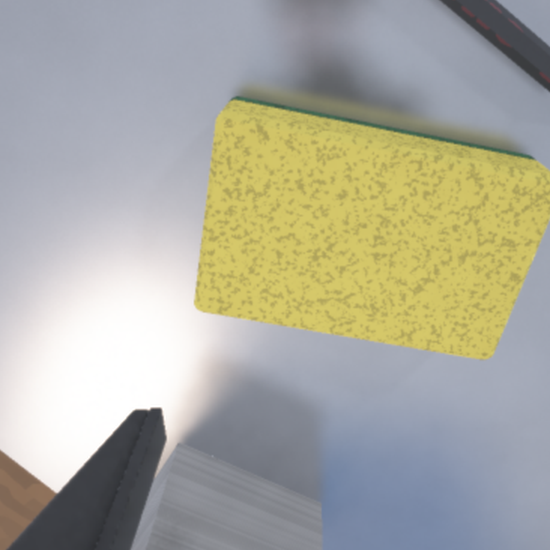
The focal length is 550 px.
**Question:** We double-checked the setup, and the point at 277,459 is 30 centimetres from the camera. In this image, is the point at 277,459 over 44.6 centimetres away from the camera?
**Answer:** No

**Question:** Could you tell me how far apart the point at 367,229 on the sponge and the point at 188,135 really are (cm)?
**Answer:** Straight line: 8.1 centimetres.

